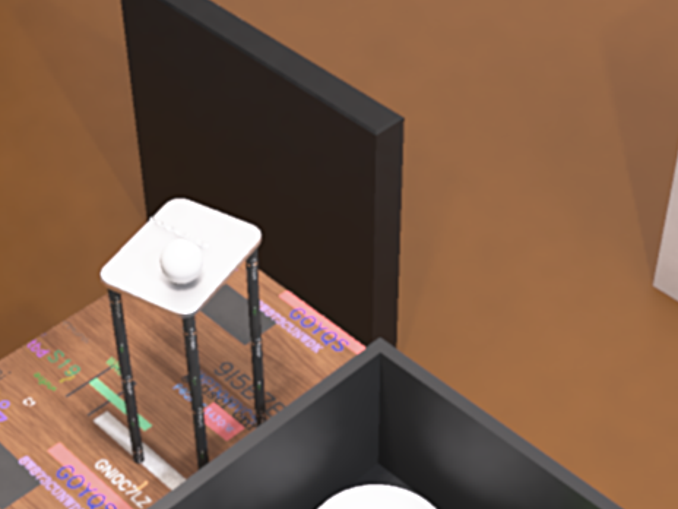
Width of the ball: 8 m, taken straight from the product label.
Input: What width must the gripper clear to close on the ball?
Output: It looks closer to 0.04 m, so I'd double-check that 8 m.
